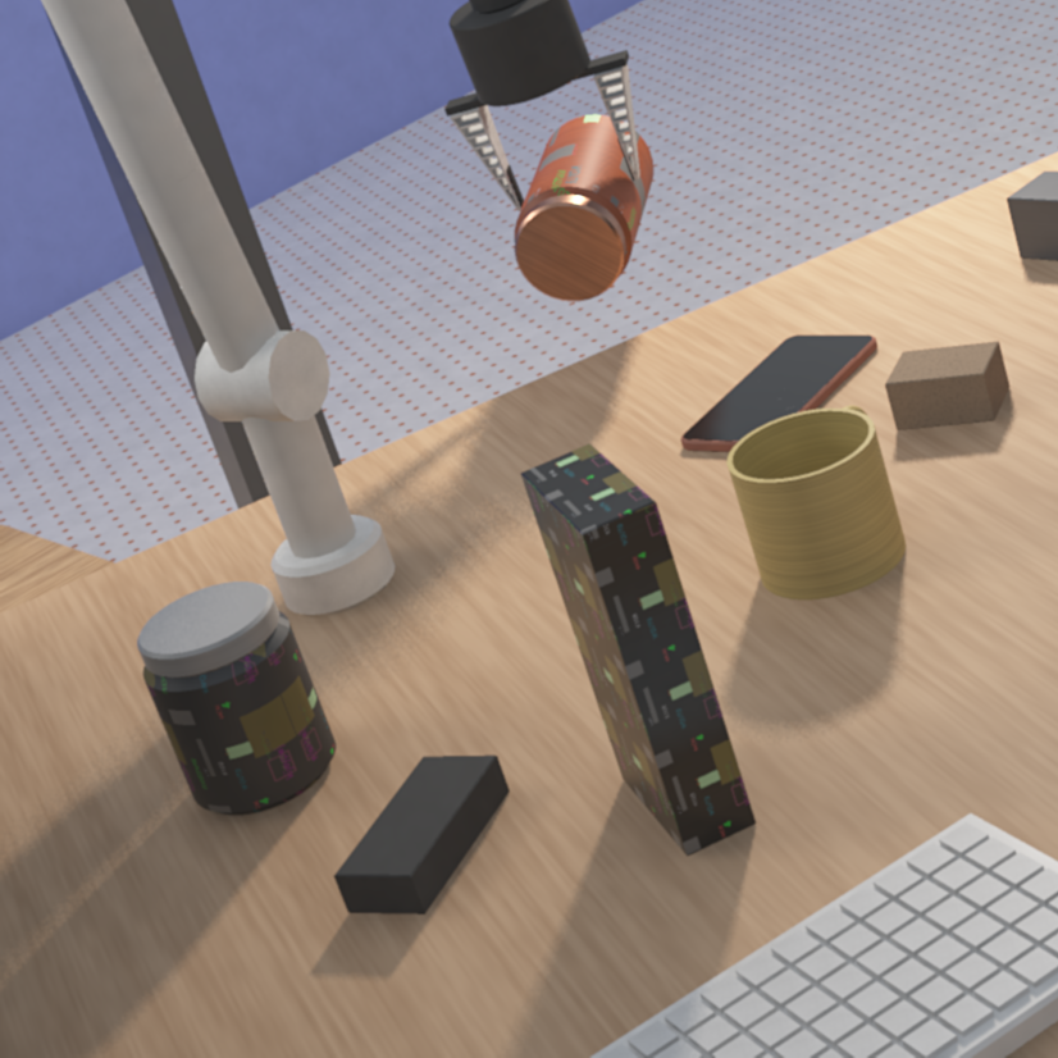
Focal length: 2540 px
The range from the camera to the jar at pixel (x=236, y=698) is 133 centimeters.
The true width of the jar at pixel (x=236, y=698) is 8 centimeters.
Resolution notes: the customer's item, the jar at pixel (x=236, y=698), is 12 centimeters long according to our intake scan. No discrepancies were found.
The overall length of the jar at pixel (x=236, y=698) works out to 12 centimeters.
